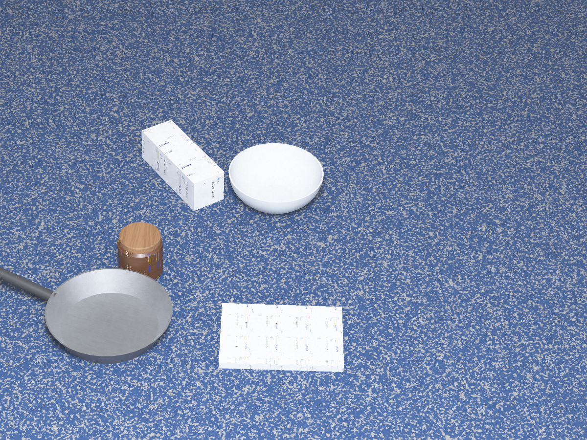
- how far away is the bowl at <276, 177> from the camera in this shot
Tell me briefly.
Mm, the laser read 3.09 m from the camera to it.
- The answer is 3.09 m.
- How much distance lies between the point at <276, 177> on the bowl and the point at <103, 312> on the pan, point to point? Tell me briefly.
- It comes to 0.52 m.
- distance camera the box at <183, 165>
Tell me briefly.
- The camera is 3 m from the box at <183, 165>.
